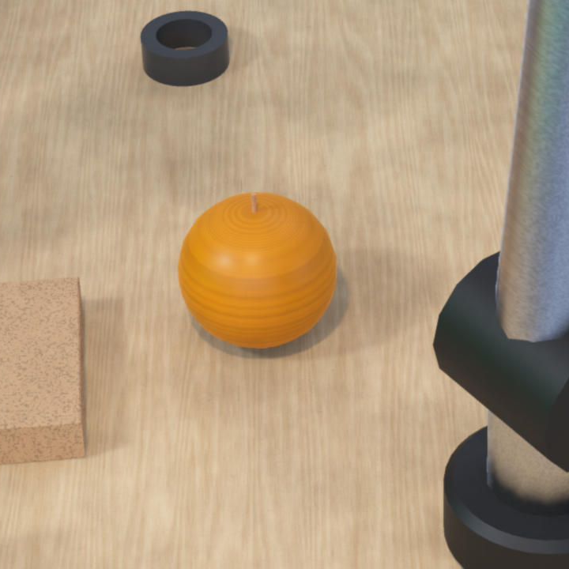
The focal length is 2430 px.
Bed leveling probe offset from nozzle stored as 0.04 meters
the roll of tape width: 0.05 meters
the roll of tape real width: 0.05 meters
